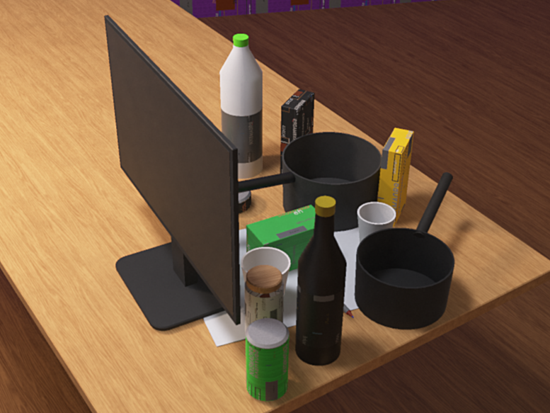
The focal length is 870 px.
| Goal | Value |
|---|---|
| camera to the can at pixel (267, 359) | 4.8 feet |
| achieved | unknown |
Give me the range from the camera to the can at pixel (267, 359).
4.3 feet

